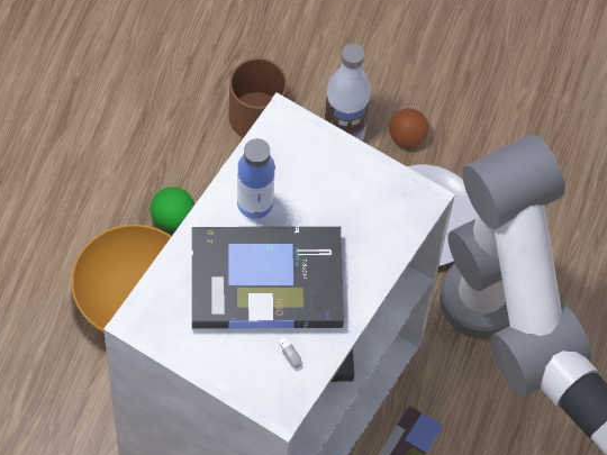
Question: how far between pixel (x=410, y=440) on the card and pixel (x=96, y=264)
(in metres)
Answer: 0.5 m

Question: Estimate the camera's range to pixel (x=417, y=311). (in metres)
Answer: 2.9 m

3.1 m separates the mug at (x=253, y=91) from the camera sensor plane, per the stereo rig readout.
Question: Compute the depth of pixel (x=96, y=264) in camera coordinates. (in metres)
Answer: 3 m

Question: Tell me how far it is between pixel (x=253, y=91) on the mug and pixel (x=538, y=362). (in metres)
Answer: 0.7 m

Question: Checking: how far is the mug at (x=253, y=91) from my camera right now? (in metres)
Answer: 3.1 m

